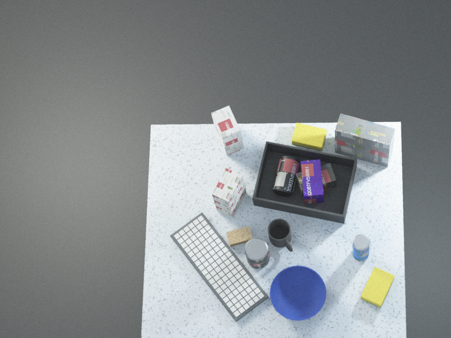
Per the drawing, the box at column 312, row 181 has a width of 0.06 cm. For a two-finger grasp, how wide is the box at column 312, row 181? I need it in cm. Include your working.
0.06 cm can't be right, so I'll go by the picture.
Distance ≈ 393.4 cm
Edges: (302, 182), (322, 180)
Size in the image = √((322 − 302)² + (182 − 180)²) = 20 px
Focal length ≈ 1230 px
True size = distance × size in the image ÷ focal length = 393.4 × 20 ÷ 1230 = 6.4 cm
